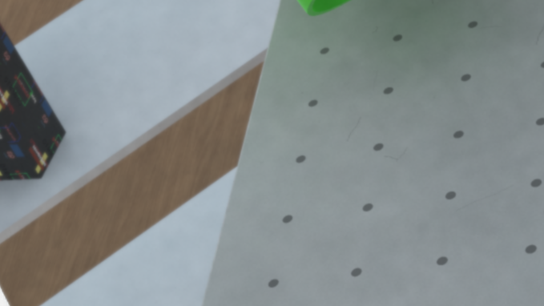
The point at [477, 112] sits 0.79 m from the camera.
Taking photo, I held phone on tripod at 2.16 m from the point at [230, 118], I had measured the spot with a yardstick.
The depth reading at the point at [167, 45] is 1.75 m.
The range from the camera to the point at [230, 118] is 2.16 m.
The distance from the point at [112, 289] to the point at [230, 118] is 0.29 m.
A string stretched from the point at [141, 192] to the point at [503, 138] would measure 1.35 m.
